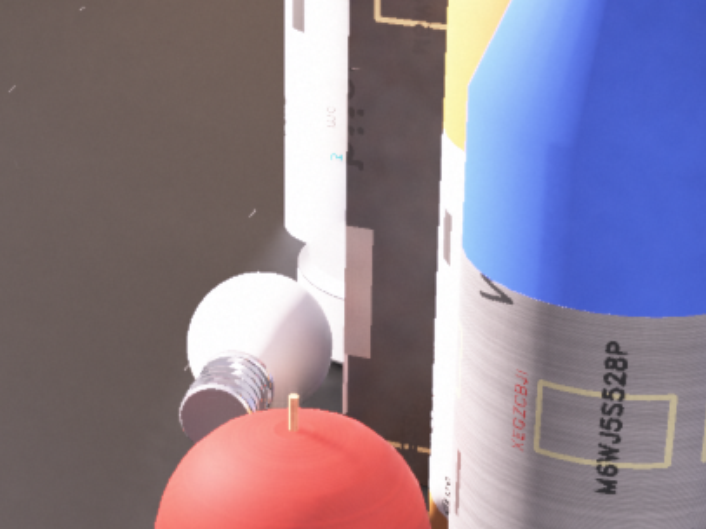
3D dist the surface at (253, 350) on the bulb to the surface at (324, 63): 7.2 inches
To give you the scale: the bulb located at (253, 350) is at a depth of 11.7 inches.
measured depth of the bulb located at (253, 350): 11.7 inches
